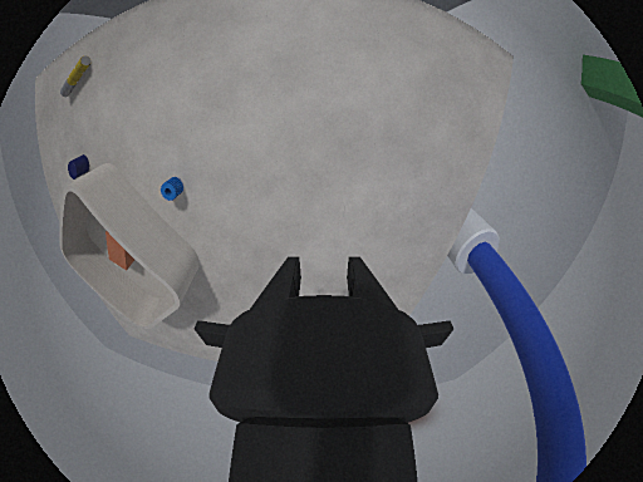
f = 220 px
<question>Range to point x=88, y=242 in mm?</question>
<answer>roughly 242 millimeters</answer>
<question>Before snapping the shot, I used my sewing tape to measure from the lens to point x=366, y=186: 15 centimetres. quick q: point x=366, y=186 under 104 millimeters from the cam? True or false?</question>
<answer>false</answer>
